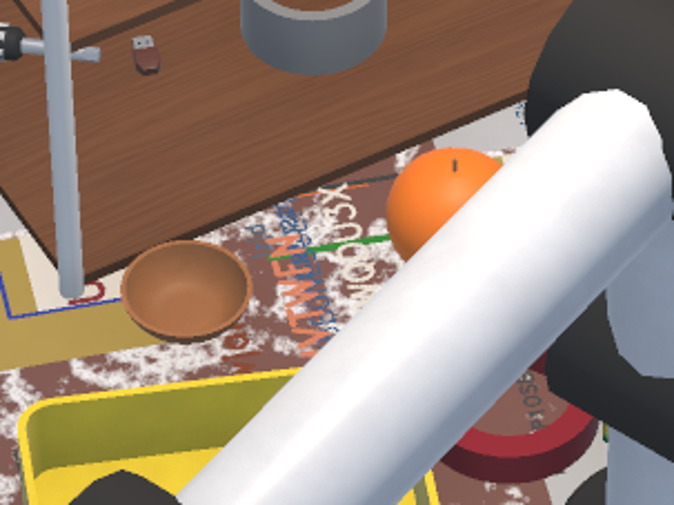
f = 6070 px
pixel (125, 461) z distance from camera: 3.57m
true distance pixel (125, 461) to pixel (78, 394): 0.06m
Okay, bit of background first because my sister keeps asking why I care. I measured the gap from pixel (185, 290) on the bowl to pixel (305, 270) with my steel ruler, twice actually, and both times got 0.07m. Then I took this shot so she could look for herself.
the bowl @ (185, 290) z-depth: 3.42m
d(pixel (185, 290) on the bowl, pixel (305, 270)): 0.07m
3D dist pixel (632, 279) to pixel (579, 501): 0.26m
